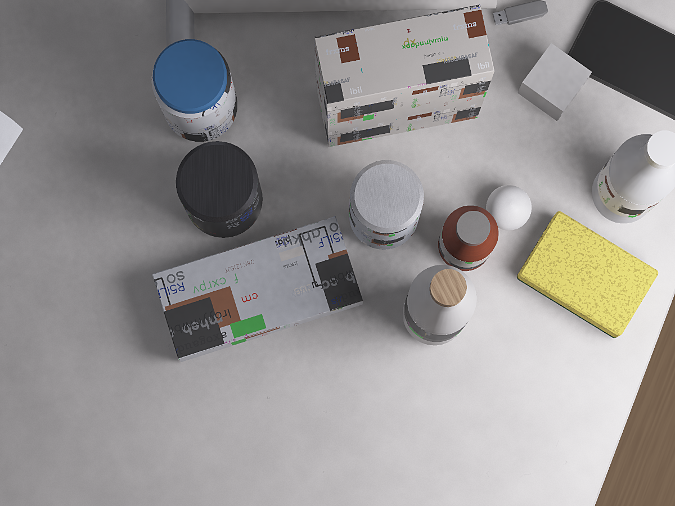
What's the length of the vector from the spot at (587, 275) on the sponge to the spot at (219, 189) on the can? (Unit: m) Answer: 0.35 m.
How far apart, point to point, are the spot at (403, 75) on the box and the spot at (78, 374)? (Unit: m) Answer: 0.44 m.
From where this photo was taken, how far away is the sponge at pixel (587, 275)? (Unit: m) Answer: 1.74 m.
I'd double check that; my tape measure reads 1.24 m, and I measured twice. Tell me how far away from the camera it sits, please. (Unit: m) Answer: 1.24 m.
